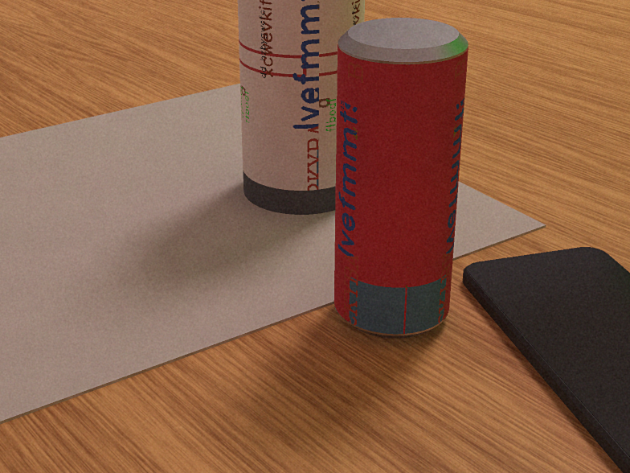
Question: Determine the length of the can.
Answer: 13.9 cm

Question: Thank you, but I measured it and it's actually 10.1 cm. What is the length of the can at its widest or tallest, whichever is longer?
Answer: 10.1 cm

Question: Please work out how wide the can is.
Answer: 3.7 cm

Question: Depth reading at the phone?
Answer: 30.2 cm

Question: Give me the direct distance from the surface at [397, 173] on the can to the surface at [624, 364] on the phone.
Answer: 9 cm

